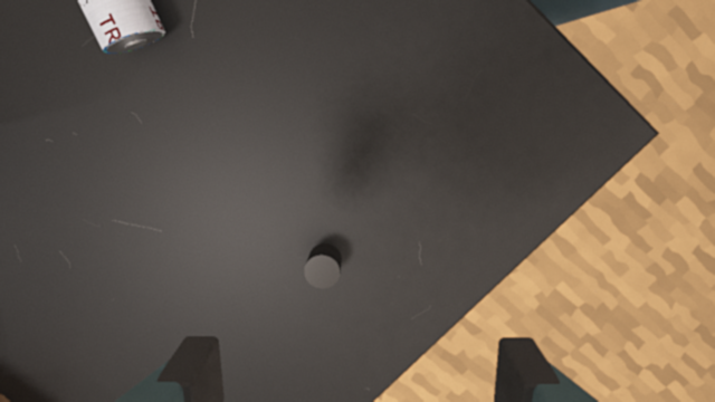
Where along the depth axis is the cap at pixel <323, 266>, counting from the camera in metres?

0.21 m

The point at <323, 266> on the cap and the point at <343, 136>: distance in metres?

0.06 m

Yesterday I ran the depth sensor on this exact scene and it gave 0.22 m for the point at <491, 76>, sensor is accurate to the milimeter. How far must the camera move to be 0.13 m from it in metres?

0.09 m

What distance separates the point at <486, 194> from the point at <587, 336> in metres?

1.24 m

